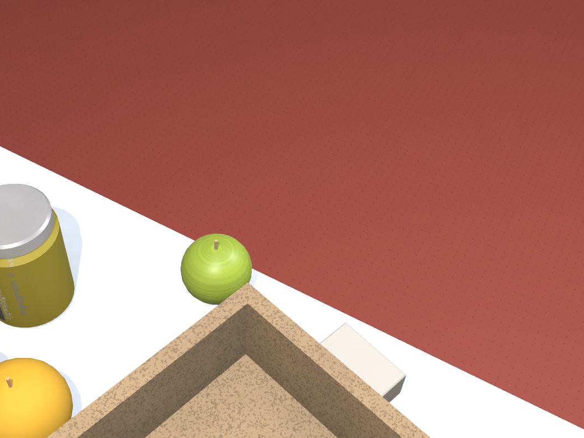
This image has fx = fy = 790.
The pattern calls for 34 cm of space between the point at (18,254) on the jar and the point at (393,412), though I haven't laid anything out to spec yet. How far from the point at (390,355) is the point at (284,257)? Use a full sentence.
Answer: Measured in 3D, the distance from the point at (284,257) to the point at (390,355) is 82.7 cm.
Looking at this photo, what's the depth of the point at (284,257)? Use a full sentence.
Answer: In camera coordinates, the point at (284,257) has a depth of 146.9 cm.
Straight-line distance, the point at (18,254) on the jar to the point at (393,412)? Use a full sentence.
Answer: A string stretched from the point at (18,254) on the jar to the point at (393,412) would measure 29.1 cm.
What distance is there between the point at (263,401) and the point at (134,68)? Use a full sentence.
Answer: The Euclidean distance from the point at (263,401) to the point at (134,68) measures 133.2 cm.
